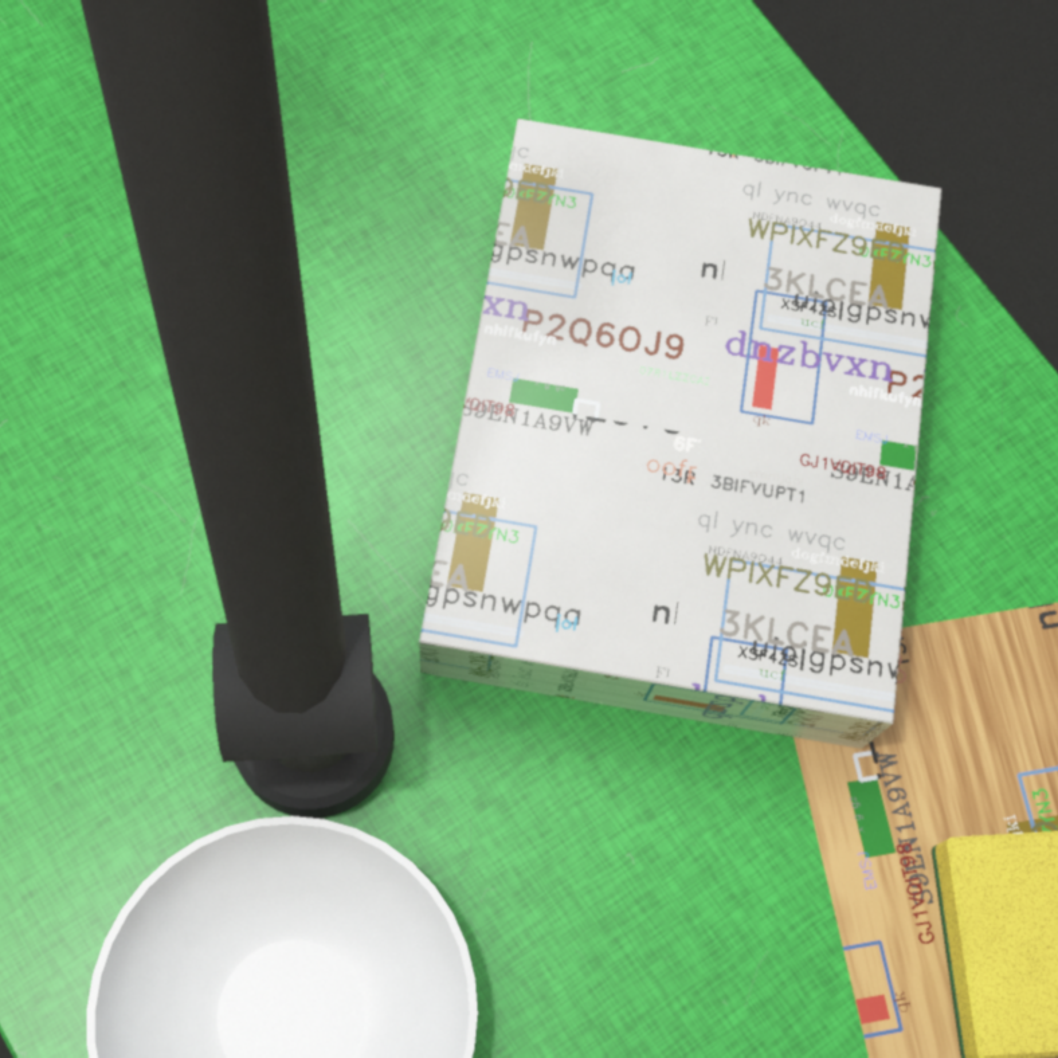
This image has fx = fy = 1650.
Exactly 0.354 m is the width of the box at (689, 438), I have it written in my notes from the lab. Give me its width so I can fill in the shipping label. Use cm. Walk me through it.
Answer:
Physical size = 35.4 cm, as given
Answer: 35.4 cm
